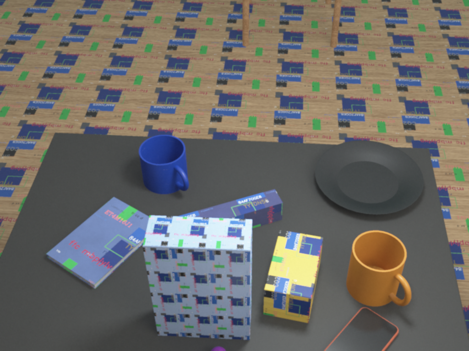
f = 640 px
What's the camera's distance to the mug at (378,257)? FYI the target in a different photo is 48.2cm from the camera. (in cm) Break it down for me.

True size ≈ 12.2 cm
Edges: (377, 230), (379, 305)
Apparent size = √((379 - 377)² + (305 - 230)²) = 75 px
Depth = focal length · true size / apparent size = 640 · 12.2 / 75 = 104.1 cm
